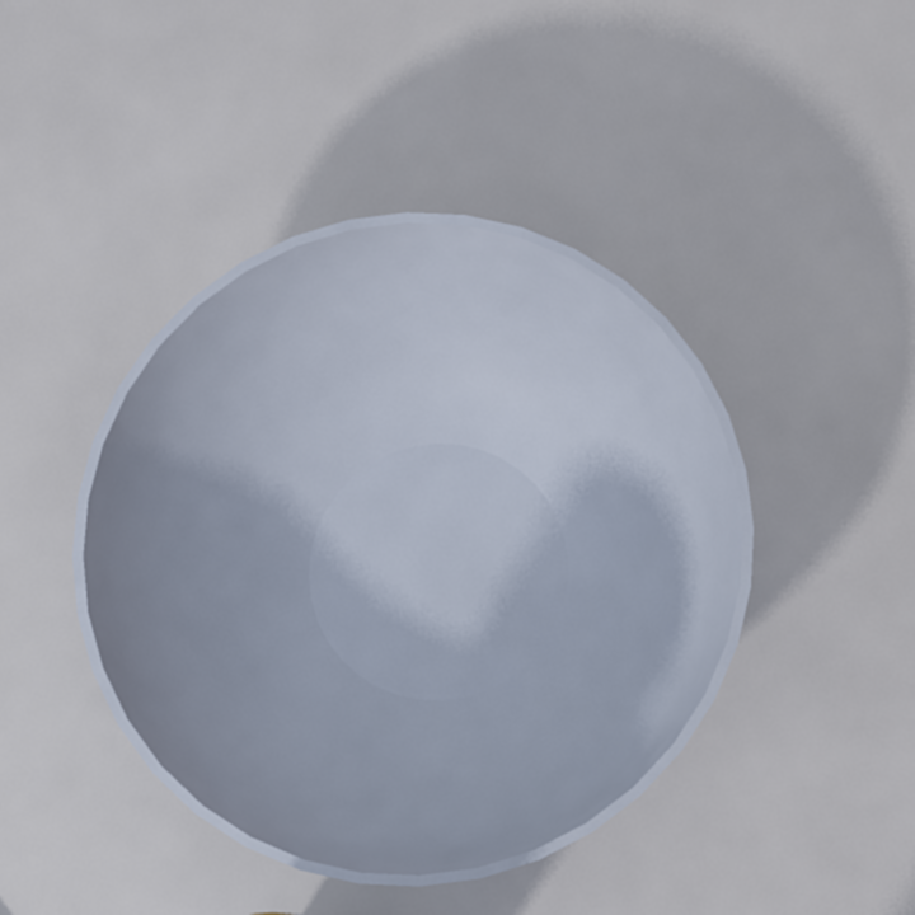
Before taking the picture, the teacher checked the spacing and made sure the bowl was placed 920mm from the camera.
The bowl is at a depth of 920mm.
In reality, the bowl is 207mm wide.
